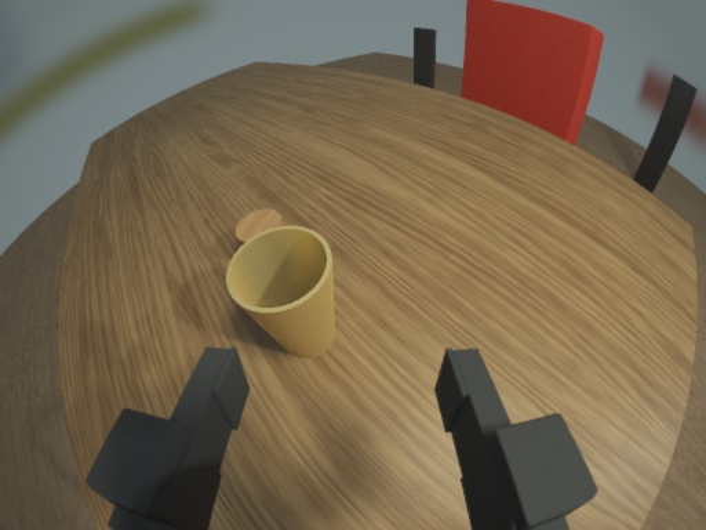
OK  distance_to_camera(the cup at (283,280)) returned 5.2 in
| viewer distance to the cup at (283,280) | 5.2 in |
